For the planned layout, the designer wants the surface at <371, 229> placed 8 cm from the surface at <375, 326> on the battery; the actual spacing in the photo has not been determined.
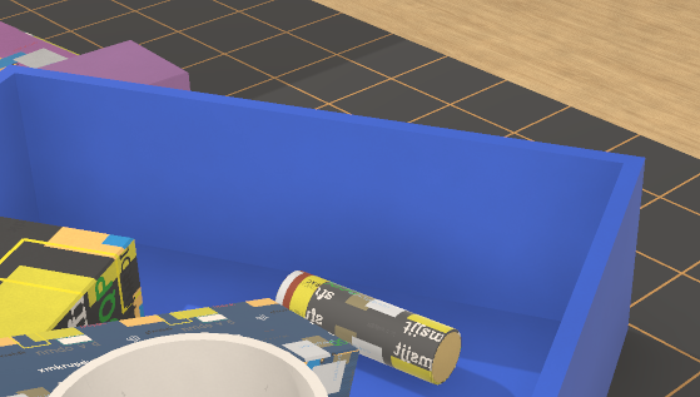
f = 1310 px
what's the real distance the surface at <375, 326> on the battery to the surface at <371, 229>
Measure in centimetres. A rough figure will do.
They're about 5 cm apart.
